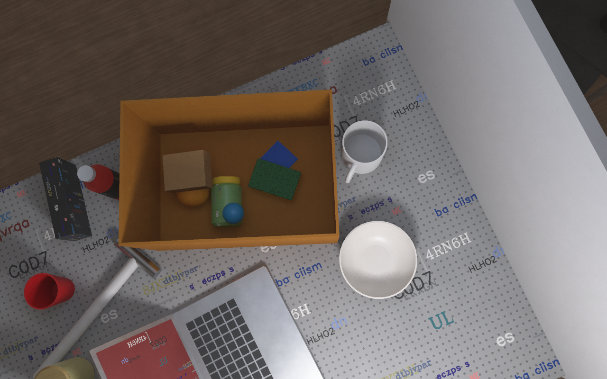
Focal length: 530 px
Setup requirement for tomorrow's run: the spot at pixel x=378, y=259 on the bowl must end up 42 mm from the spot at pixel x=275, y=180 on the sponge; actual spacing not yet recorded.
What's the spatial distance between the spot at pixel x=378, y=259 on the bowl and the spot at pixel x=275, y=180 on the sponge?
270 mm
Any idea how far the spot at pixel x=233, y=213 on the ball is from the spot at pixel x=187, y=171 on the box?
122 mm
